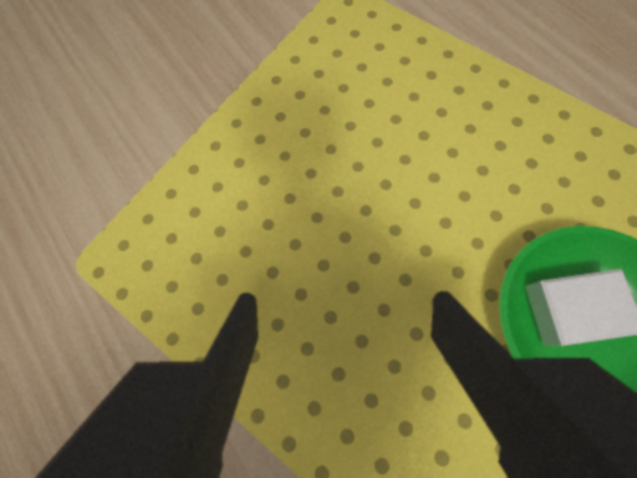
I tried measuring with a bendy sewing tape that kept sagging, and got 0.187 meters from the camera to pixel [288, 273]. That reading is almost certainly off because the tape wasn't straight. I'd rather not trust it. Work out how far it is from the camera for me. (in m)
Looks like 0.173 meters.
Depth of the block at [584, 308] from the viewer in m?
About 0.14 meters from the camera.
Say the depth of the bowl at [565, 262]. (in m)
0.161 meters, roughly.
